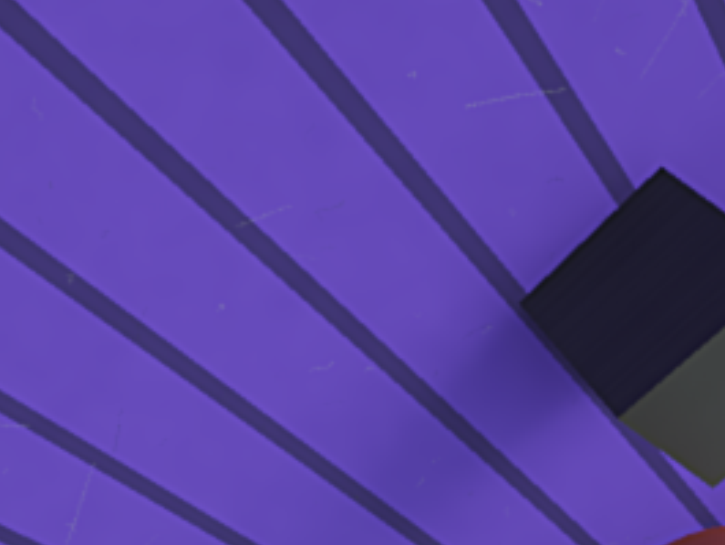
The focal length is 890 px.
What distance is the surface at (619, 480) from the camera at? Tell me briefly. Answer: That's 0.262 metres.
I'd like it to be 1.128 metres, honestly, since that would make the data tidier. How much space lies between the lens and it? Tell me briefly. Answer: The depth is 0.262 metres.
